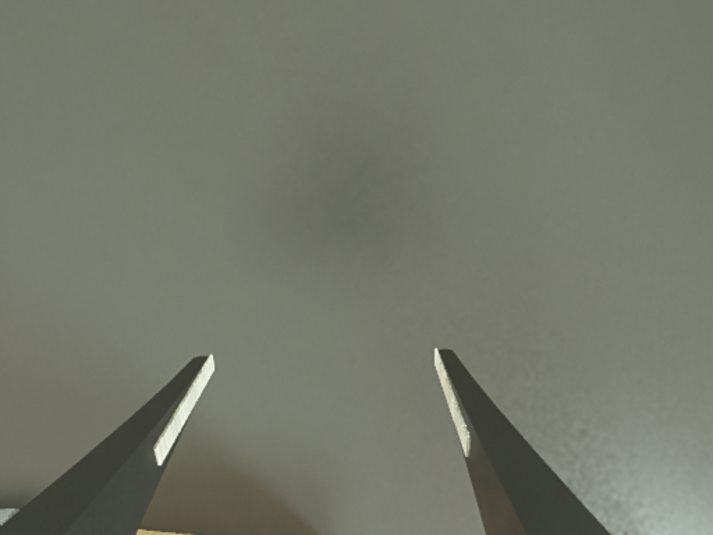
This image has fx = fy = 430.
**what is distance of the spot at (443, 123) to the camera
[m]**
about 0.141 meters

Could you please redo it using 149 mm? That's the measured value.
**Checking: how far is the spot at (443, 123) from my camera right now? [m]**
0.149 meters

